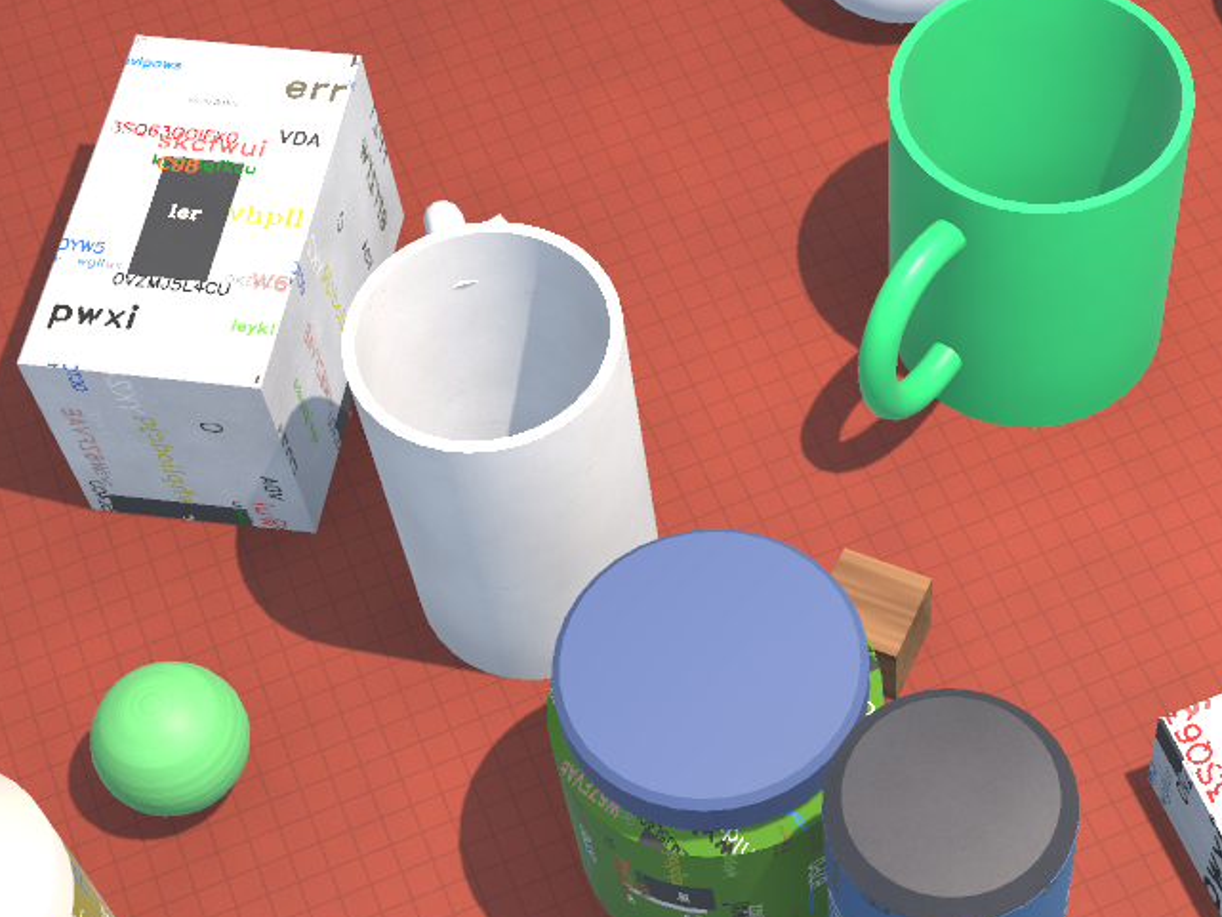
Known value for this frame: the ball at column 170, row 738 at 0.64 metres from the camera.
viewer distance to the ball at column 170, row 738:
0.64 metres
